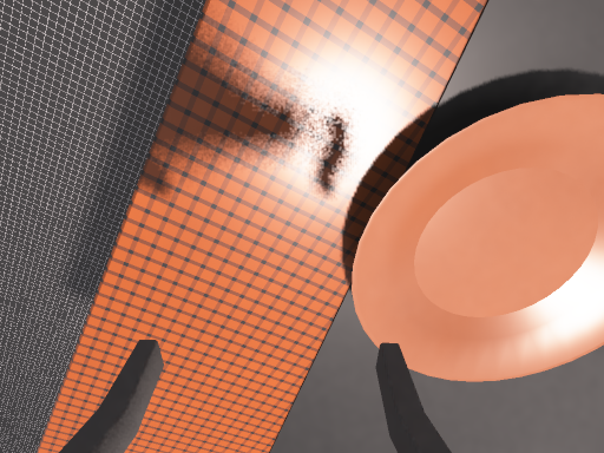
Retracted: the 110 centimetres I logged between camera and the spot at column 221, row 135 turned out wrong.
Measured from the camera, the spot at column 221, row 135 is 18.4 centimetres away.
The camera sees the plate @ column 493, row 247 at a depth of 21.5 centimetres.
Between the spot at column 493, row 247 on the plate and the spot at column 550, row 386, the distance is 15.9 centimetres.
